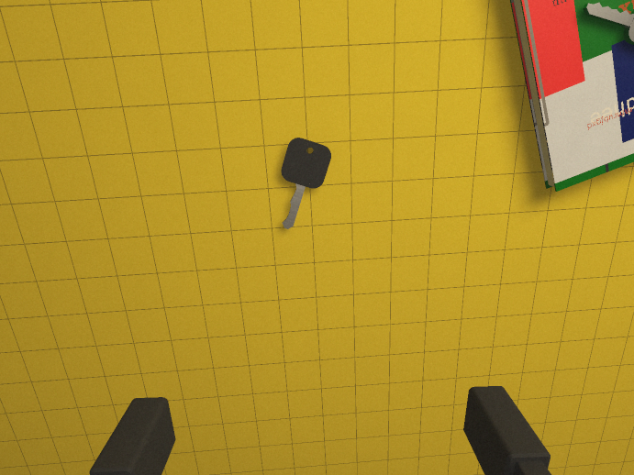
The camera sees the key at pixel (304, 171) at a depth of 9 inches.
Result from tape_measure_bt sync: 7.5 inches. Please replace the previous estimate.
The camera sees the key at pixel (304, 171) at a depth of 7.5 inches.
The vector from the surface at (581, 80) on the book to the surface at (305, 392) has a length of 9.1 inches.
